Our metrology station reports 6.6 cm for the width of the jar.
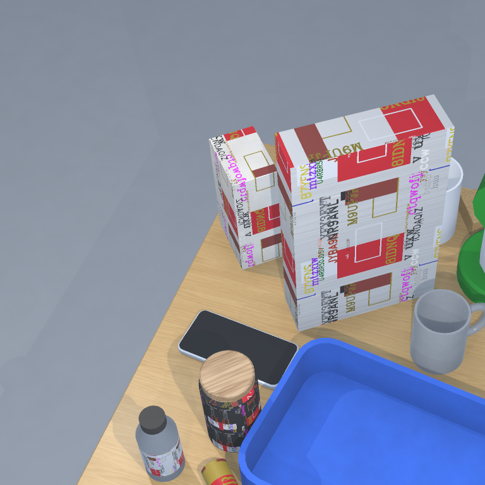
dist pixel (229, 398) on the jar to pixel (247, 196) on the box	29.2 cm
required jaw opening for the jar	6.6 cm
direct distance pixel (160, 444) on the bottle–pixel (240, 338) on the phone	22.4 cm
